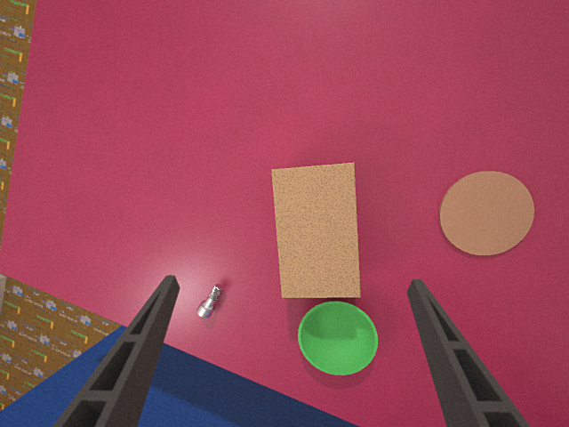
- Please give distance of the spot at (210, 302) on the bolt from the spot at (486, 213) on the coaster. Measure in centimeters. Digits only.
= 31.3
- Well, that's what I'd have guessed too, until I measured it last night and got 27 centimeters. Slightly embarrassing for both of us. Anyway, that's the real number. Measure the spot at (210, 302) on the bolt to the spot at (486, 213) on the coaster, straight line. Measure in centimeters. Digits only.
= 27
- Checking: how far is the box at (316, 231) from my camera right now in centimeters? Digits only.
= 22.6
